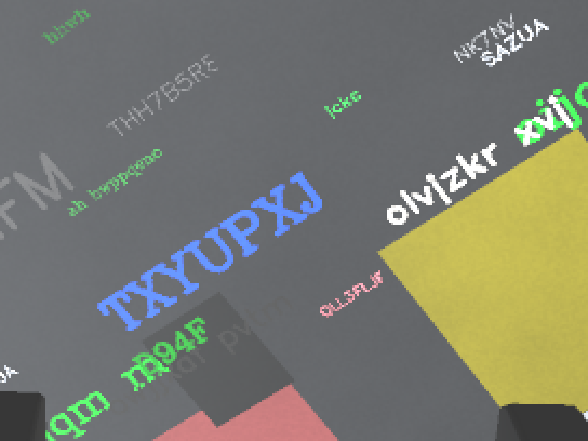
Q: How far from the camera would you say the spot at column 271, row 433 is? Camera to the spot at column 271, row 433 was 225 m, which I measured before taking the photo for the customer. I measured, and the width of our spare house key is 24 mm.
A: It looks closer to 225 mm, so I'd double-check that 225 m.
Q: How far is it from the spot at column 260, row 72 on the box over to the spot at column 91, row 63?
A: I'd say 26 mm.
